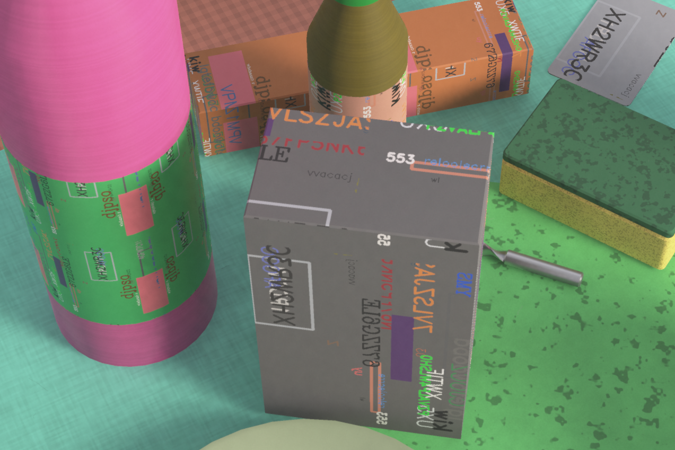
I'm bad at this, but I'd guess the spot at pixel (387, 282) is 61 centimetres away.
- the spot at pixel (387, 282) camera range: 67.2 centimetres
